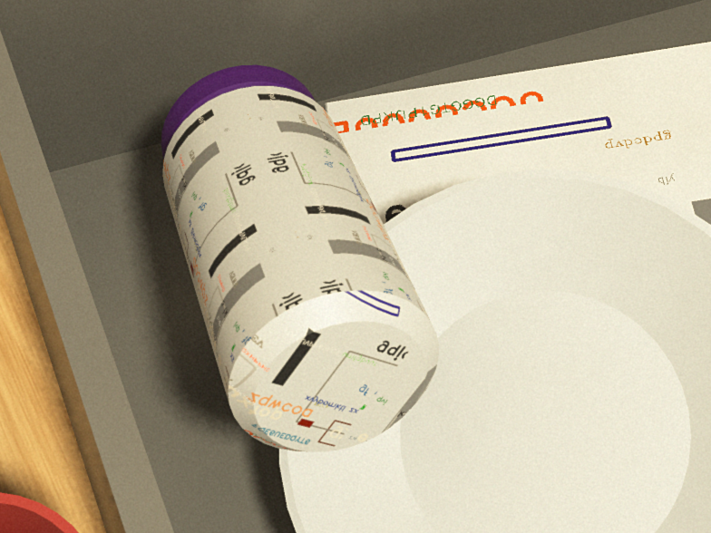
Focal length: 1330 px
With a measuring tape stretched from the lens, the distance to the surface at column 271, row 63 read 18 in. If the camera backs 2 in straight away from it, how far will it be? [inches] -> 20 in
